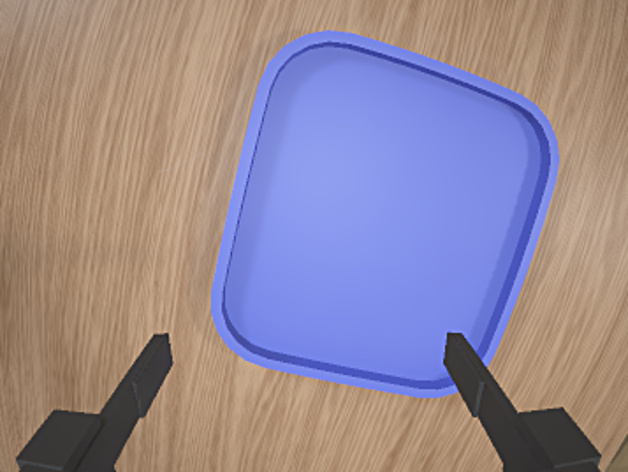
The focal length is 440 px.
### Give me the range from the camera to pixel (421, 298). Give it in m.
0.265

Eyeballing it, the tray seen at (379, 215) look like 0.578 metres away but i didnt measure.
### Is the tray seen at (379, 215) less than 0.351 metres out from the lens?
yes

